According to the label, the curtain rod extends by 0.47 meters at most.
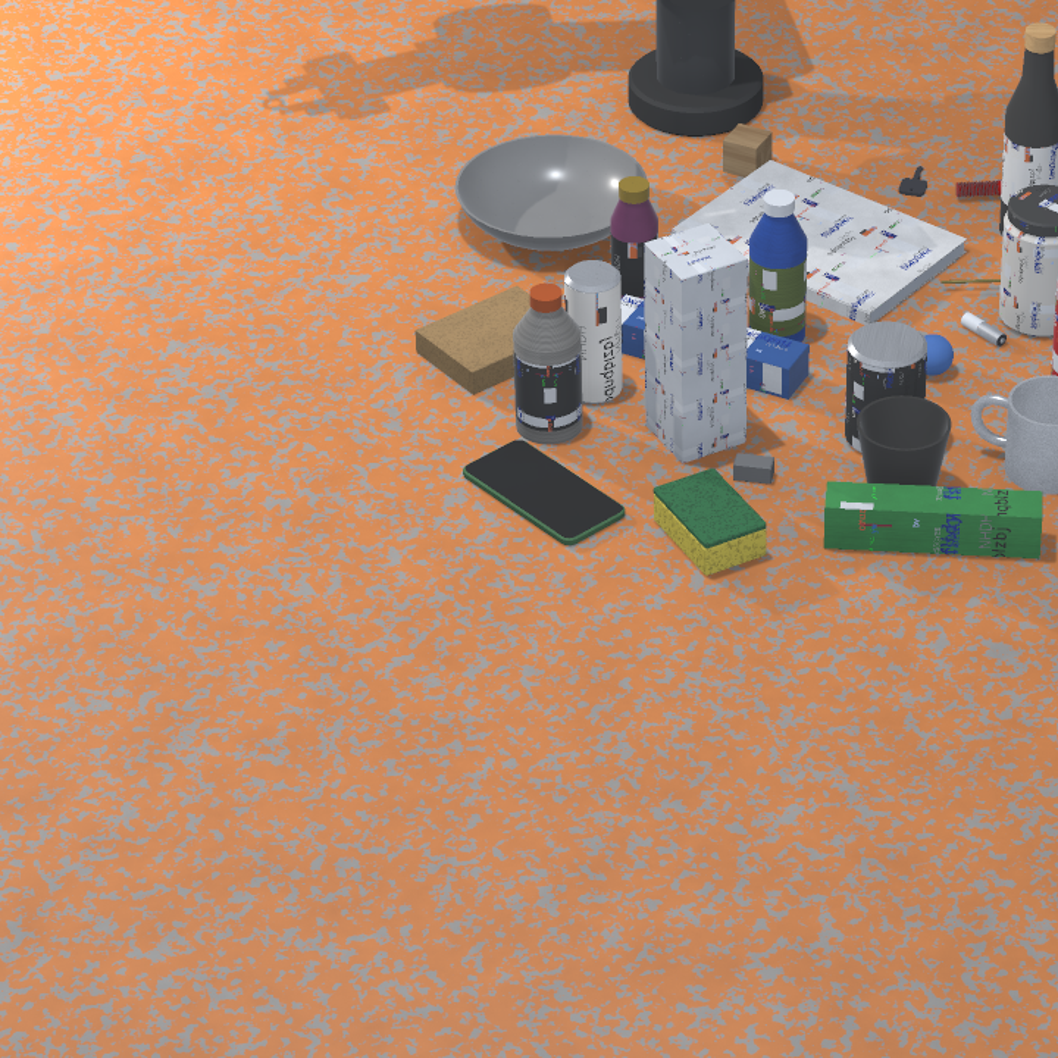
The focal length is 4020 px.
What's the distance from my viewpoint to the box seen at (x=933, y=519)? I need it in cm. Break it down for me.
Actual size ≈ 6.0 cm
Endpoints: (931, 553), (934, 487)
Size in the image = sqrt((934 - 931)^2 + (553 - 487)^2) = 66 px
Distance = focal length * actual size / size in the image = 4020 * 6.0 / 66 = 365.5 cm
